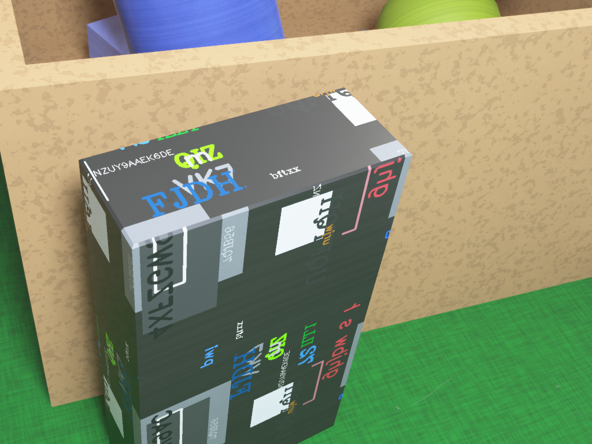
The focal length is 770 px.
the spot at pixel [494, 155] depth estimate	32.6 cm
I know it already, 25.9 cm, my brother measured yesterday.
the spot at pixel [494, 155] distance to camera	25.9 cm
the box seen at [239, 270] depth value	18.1 cm
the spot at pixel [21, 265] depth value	31.4 cm
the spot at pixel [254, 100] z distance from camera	20.5 cm
